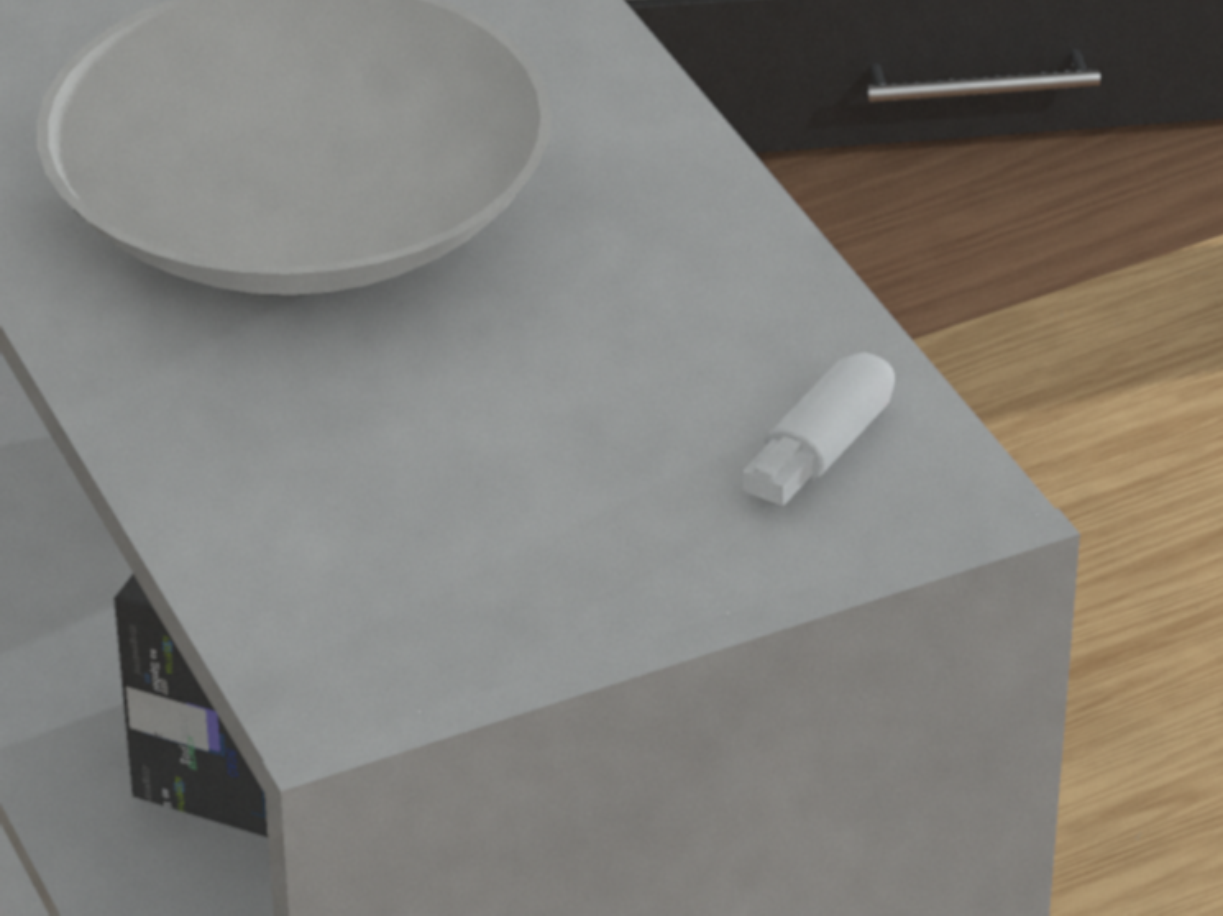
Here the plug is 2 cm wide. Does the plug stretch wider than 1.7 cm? yes
